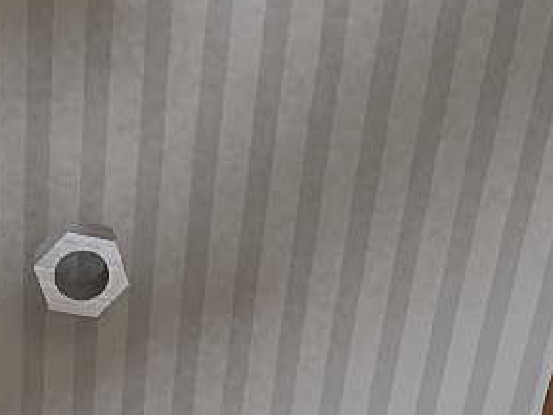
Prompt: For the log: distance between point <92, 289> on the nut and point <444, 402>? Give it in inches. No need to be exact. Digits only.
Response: 4

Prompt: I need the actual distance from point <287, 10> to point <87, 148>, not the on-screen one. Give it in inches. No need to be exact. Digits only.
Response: 2

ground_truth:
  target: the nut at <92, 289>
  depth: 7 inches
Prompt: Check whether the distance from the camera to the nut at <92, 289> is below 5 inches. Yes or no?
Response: No.

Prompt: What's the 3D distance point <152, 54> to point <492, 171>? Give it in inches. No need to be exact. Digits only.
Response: 3

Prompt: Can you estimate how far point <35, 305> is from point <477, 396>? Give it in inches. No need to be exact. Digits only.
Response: 5

